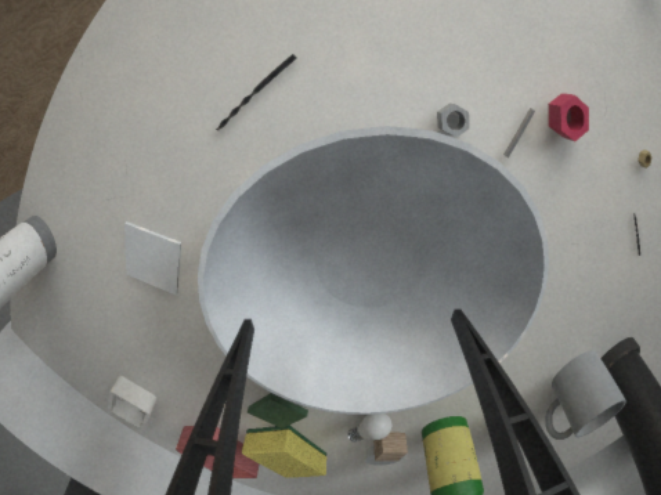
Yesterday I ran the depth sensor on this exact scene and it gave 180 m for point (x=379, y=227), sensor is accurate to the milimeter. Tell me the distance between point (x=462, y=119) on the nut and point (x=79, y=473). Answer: Straight line: 661 millimeters.
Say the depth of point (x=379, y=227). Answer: That 180 m doesn't fit this picture. I'd estimate 176 millimeters.
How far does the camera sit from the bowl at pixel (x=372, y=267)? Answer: The depth is 190 millimeters.
